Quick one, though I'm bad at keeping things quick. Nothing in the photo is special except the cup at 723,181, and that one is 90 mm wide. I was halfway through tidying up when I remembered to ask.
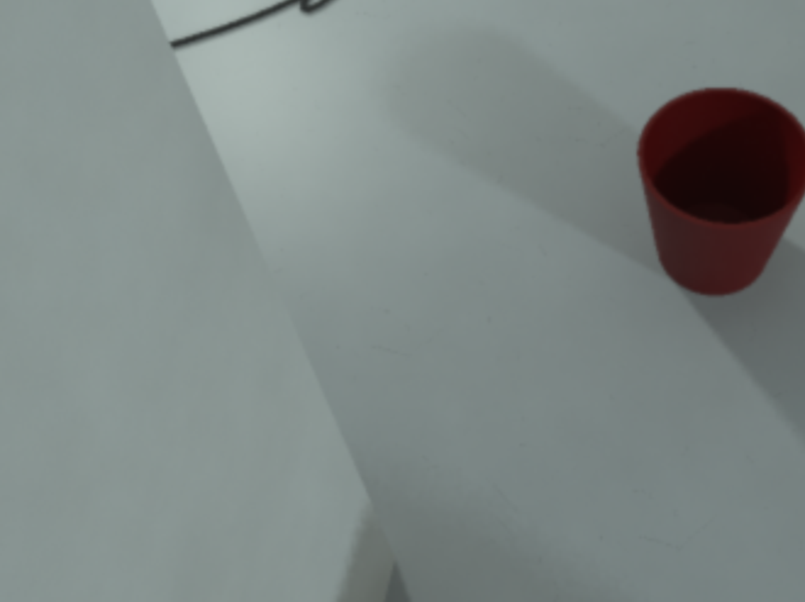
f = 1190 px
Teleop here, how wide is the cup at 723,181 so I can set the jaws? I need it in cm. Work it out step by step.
Real size = 9.0 cm, as given
So the width is 9.0 cm.
